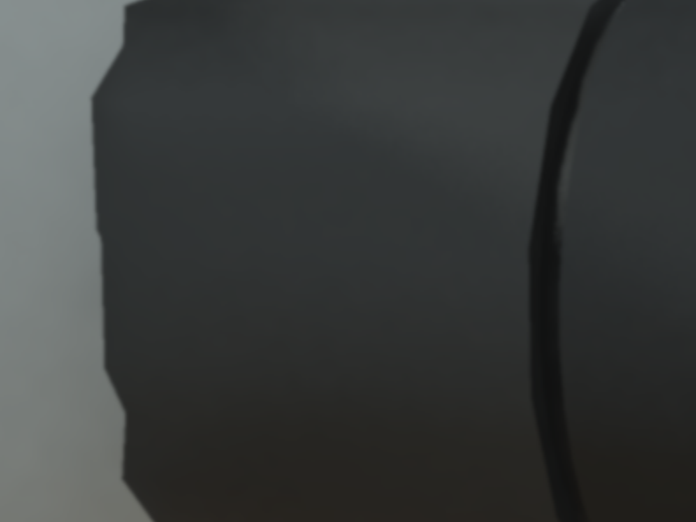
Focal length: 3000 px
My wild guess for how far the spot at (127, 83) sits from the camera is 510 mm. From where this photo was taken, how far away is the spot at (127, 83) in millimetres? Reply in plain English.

About 278 mm from the camera.

